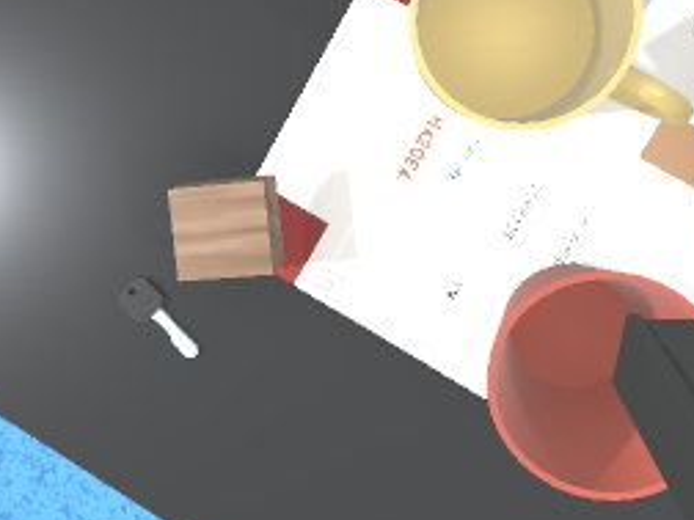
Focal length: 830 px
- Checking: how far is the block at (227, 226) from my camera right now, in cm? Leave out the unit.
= 37.8
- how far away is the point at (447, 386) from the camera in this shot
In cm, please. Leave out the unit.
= 41.8
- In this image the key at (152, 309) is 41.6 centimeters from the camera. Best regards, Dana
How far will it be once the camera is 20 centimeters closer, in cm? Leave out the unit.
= 21.6
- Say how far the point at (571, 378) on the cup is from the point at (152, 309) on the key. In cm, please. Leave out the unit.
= 20.3
